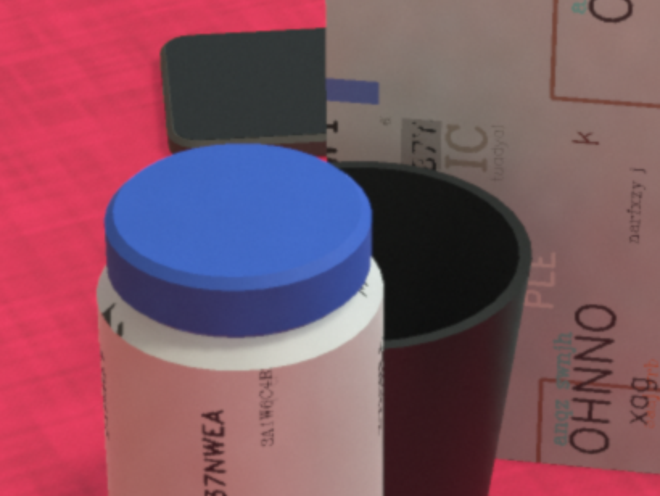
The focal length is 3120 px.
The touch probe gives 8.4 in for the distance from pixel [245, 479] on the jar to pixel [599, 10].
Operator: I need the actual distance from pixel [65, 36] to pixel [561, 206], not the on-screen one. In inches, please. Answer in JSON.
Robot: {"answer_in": 14.4}
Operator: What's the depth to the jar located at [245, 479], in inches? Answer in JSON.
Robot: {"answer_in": 32.6}
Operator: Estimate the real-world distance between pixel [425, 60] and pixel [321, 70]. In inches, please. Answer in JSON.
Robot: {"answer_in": 11.2}
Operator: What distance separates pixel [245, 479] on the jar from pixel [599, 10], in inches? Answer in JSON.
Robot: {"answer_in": 8.4}
